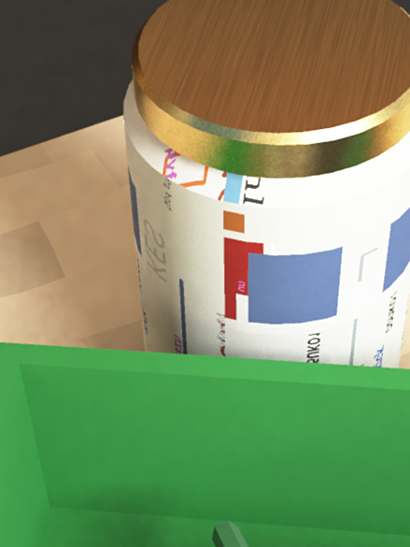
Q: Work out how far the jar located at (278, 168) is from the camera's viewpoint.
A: 28.9 cm
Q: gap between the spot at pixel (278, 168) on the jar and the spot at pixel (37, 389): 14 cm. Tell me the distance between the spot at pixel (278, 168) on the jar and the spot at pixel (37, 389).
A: 14 cm
